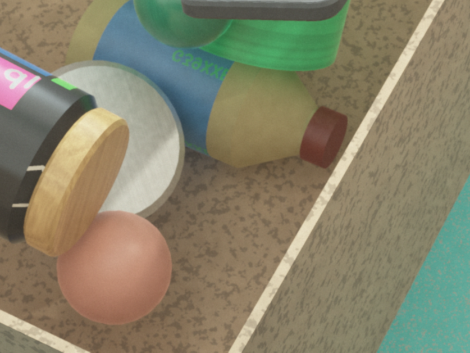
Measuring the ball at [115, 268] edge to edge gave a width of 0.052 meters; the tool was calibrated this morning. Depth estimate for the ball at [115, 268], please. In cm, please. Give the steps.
Physical span = 5.2 cm, as given
Endpoints: (78, 312), (156, 228)
Span in the image = sqrt((156 - 78)^2 + (312 - 228)^2) = 115 px
Focal length ≈ 1510 px
Distance from the camera = focal length * physical span / span in the image = 1510 * 5.2 / 115 = 68.3 cm
